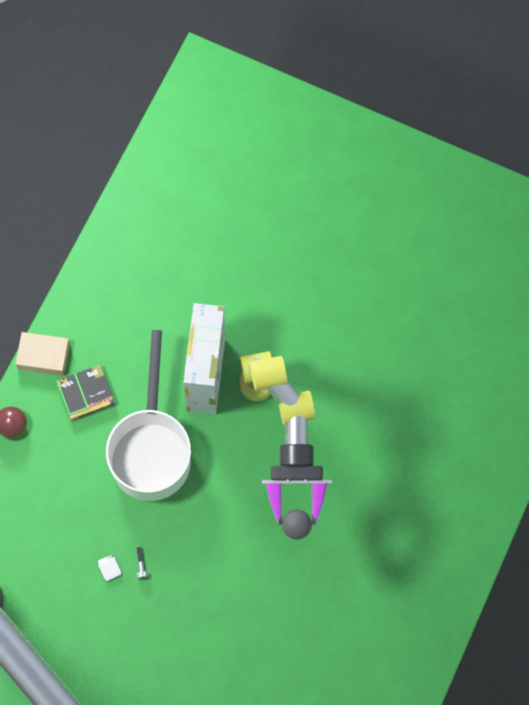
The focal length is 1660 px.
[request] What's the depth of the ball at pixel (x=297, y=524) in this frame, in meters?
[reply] 3.1
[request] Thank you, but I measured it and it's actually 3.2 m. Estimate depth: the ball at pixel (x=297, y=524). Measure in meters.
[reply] 3.2
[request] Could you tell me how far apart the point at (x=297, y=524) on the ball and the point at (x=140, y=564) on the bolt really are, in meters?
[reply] 0.5
